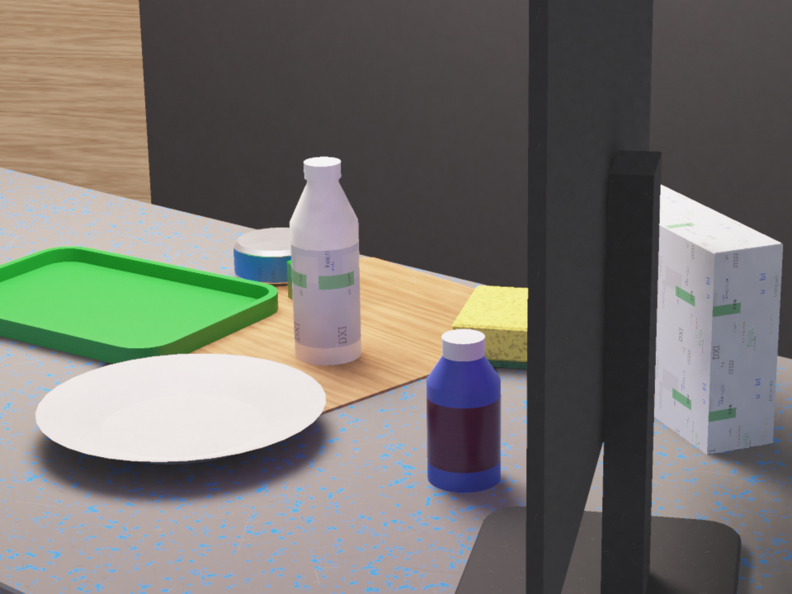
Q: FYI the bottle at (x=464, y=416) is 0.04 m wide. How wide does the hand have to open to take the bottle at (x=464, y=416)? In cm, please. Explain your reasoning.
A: True span = 4.0 cm (given)
There's nothing to calculate: the width is 4.0 cm.
